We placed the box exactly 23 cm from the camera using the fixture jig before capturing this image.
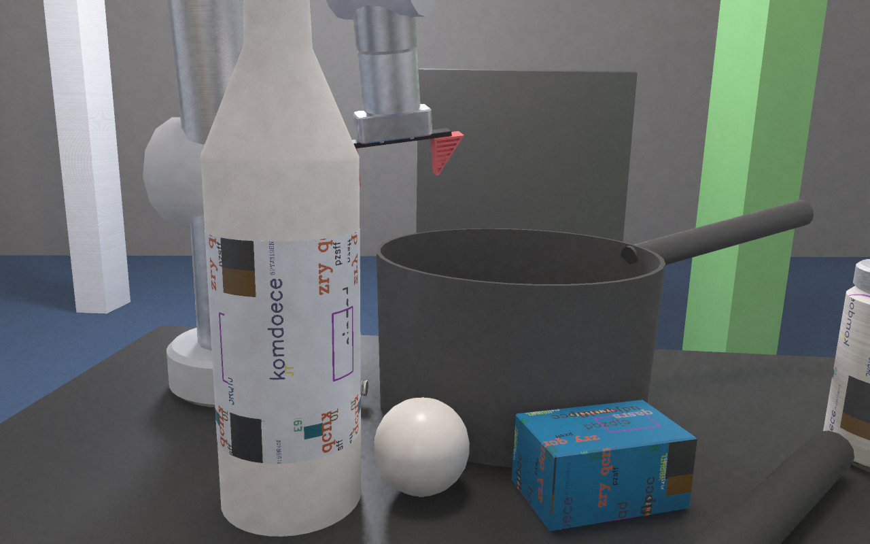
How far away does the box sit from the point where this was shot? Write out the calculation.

Distance from the camera ≈ 23.0 cm (from the question)
No estimate is needed, so the answer is 23.0 cm.
